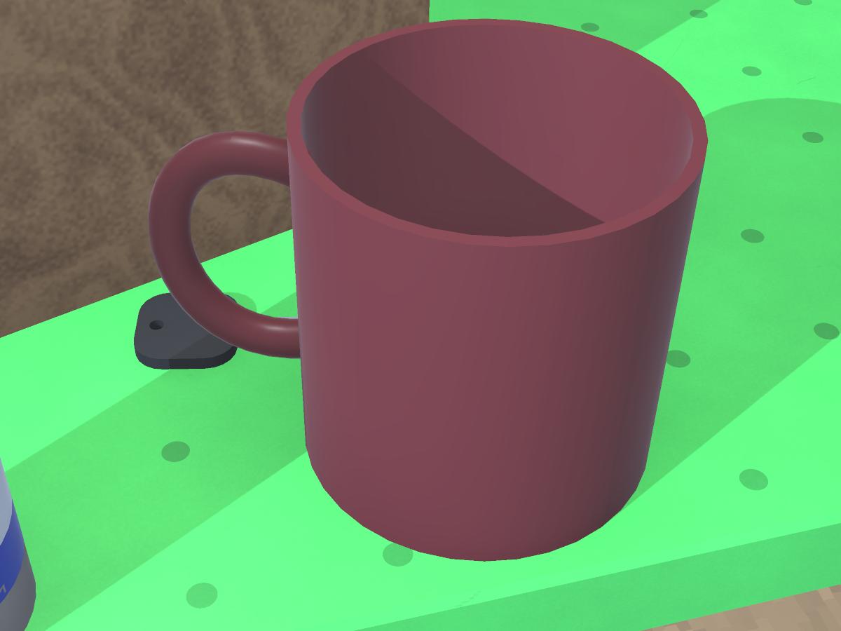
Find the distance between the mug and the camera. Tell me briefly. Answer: About 25 centimeters.
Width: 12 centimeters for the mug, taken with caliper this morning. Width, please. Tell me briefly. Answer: Based on your figure, 12 centimeters.
